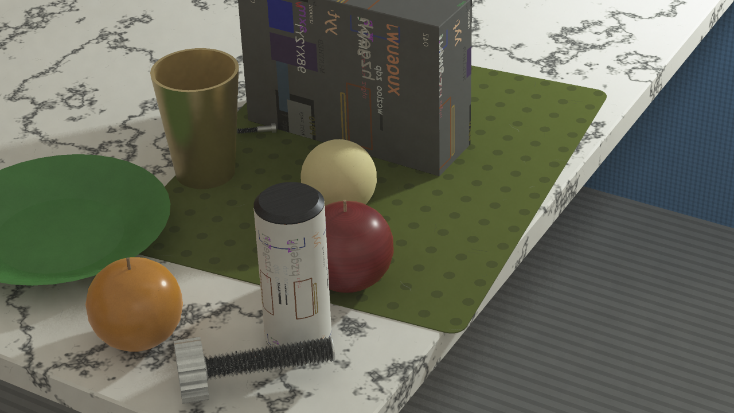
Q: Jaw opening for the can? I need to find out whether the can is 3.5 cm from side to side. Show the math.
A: Distance ≈ 116.5 cm
Opposite edges: (258, 266), (327, 260)
Apparent span = √((327 - 258)² + (266 - 260)²) = 69 px
Focal length ≈ 1540 px
Physical span = distance × apparent span / focal length = 116.5 × 69 / 1540 = 5.2 cm
